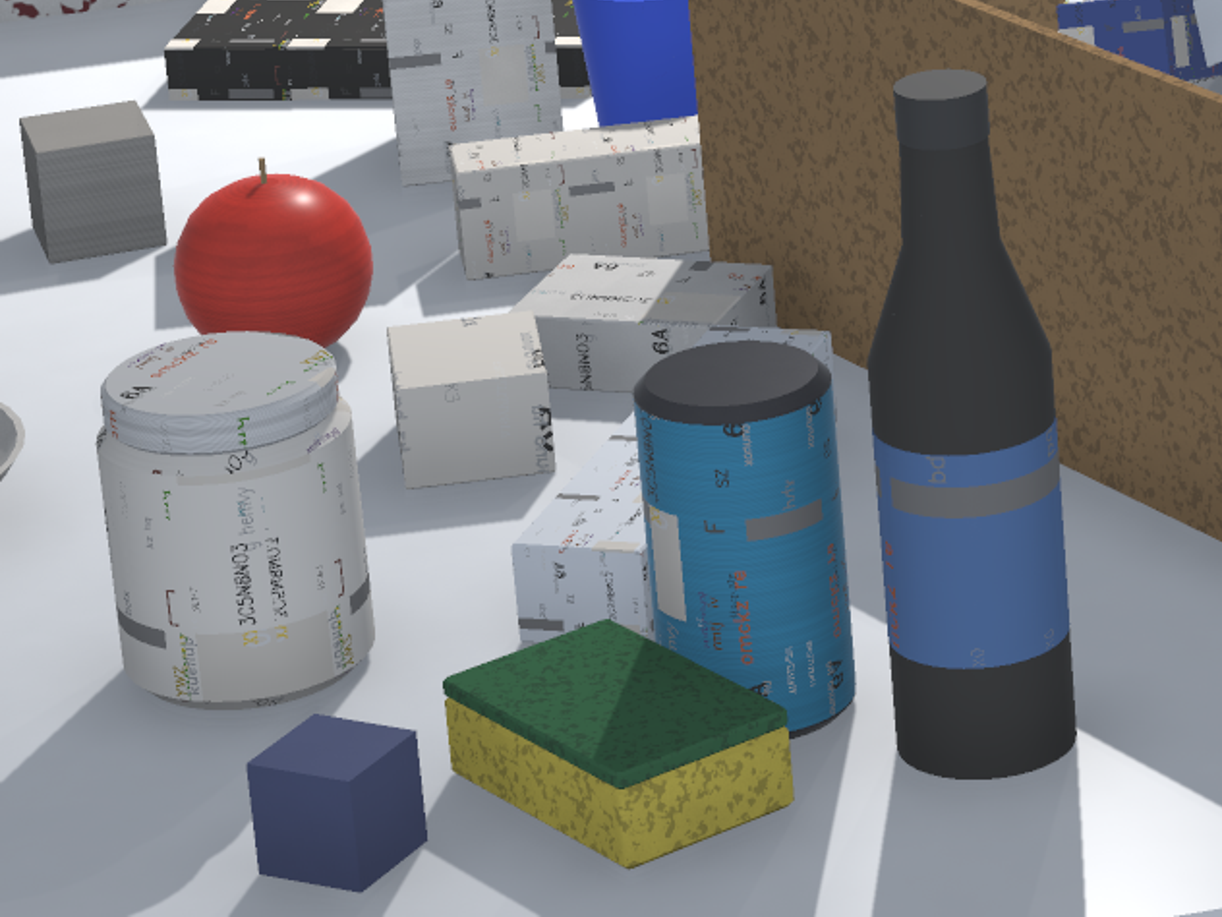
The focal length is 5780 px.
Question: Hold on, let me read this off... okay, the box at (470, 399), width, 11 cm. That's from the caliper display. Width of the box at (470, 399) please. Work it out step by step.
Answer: Physical size ~ 11.0 cm (as stated)
No estimate is needed, so the answer is 11.0 cm.
